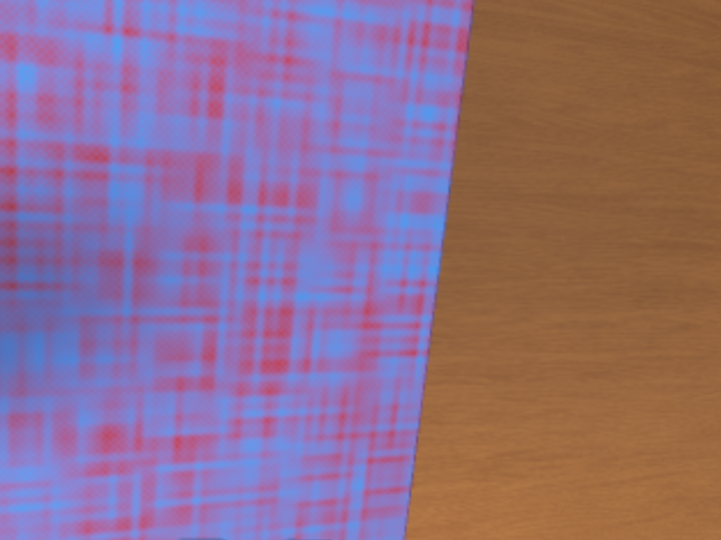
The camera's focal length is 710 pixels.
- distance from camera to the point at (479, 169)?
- 97.6 cm
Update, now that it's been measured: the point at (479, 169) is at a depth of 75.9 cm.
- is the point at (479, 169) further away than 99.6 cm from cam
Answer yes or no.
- no
